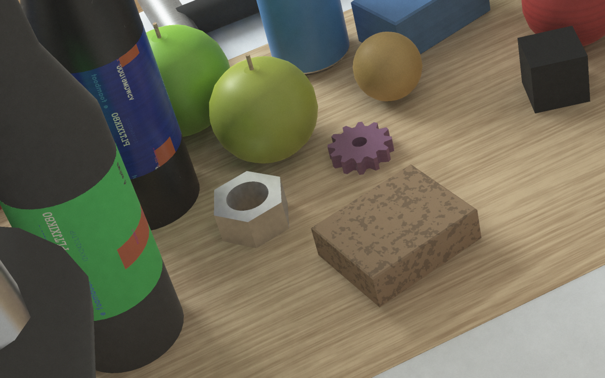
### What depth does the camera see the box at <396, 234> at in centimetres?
~57.8 centimeters

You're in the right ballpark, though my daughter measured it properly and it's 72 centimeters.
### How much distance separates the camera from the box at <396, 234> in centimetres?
72 centimeters

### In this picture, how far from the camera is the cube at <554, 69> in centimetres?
~80.2 centimeters

